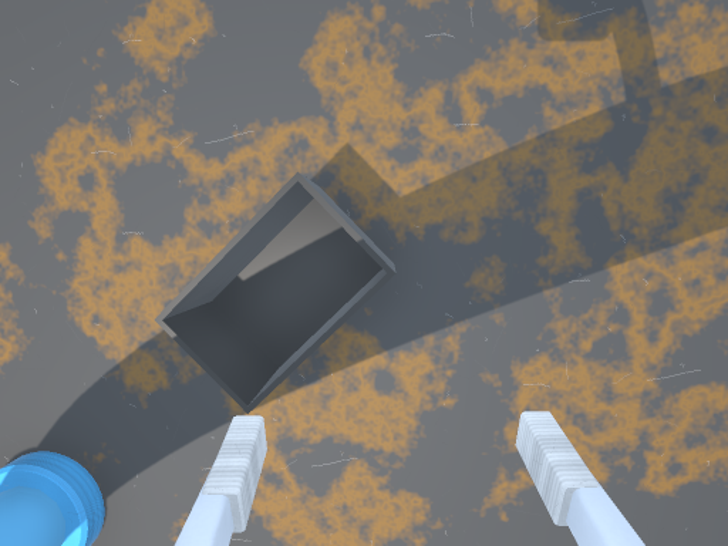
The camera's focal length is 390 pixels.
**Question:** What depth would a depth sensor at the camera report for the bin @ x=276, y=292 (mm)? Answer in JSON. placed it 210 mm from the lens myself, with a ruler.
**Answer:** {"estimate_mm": 210}

